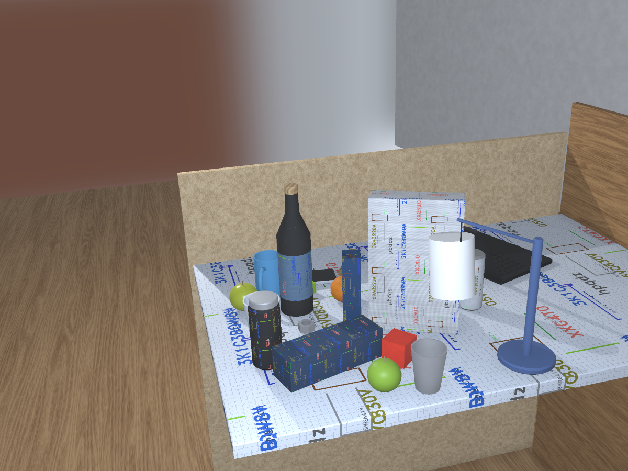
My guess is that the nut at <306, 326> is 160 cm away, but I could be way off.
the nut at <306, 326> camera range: 138 cm.
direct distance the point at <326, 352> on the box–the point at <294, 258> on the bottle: 26.6 cm.
